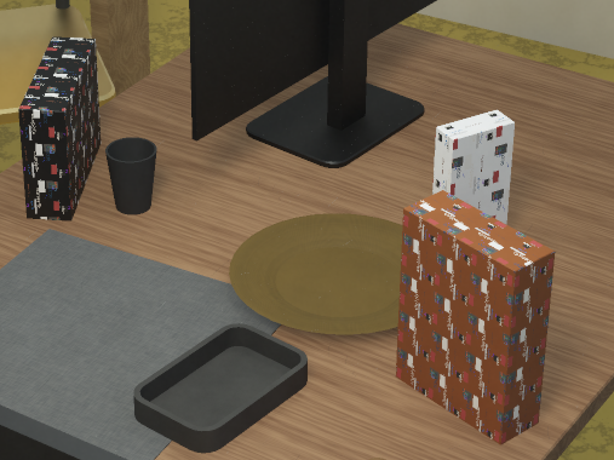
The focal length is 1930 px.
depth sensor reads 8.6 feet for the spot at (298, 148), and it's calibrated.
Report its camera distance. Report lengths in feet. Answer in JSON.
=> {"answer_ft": 8.6}
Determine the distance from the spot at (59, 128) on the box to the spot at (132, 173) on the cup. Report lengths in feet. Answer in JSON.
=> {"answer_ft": 0.4}
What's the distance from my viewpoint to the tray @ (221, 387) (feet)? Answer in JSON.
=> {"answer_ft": 7.1}
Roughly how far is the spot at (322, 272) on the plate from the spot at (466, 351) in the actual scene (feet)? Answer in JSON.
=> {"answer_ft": 1.1}
